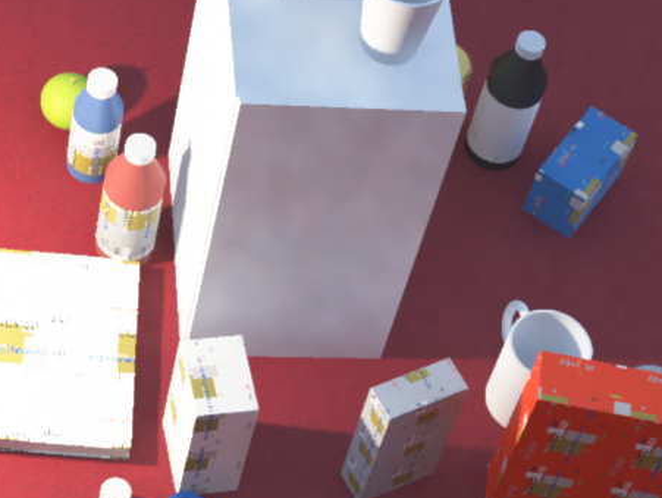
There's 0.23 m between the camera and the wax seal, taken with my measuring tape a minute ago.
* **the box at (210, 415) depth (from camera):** 2.19 m
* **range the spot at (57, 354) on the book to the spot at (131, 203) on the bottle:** 0.17 m
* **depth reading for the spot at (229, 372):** 2.22 m
